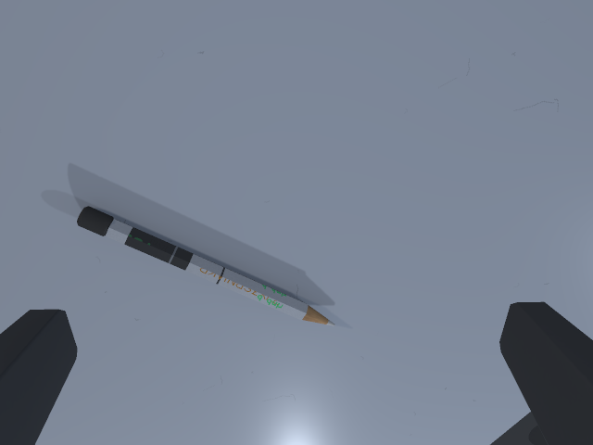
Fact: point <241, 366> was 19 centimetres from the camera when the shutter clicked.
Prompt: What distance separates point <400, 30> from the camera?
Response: 13.3 centimetres

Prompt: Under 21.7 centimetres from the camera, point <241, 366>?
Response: yes

